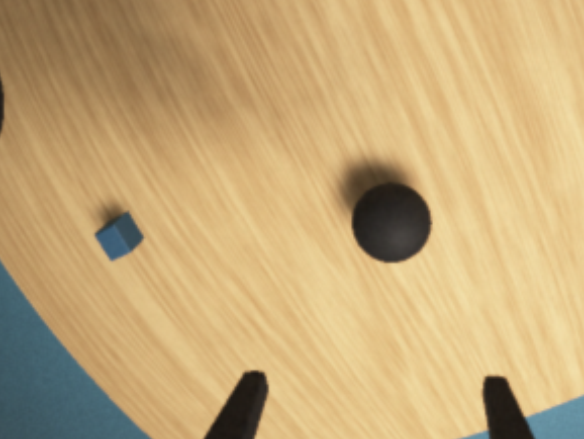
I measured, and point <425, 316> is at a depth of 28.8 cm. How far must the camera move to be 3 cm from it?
25.8 cm
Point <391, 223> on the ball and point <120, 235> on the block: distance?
around 17.2 cm
